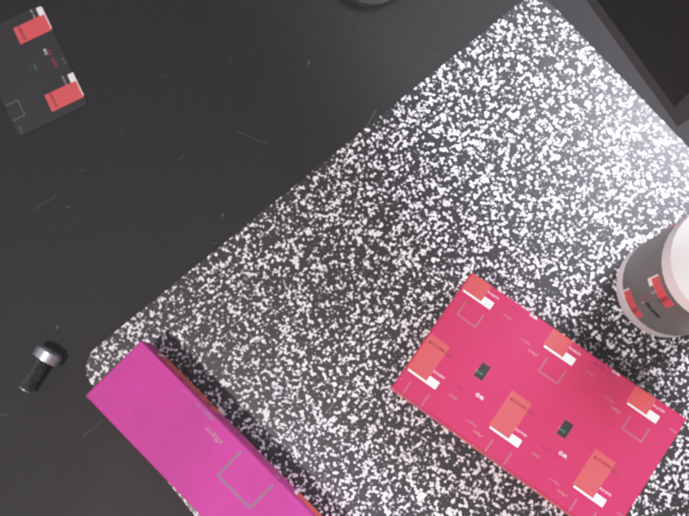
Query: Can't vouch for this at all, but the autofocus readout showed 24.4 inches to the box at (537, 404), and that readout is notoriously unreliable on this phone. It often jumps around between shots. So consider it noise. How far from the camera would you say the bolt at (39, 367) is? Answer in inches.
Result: 23.1 inches
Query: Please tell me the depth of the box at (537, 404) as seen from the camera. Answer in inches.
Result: 21.9 inches
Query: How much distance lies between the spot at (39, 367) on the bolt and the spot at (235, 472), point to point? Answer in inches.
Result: 6 inches
